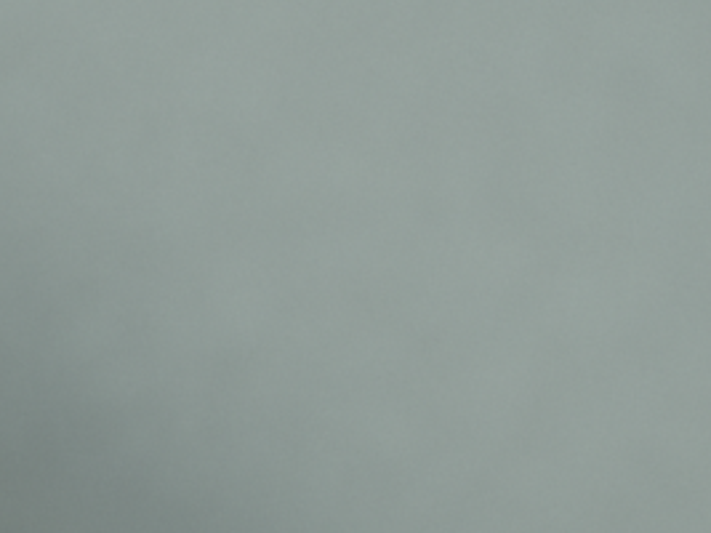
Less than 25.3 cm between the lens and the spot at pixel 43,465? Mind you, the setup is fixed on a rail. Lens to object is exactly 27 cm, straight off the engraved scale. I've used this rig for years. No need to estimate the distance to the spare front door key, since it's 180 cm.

No.

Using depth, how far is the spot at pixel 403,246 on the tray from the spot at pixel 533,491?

4.7 cm.

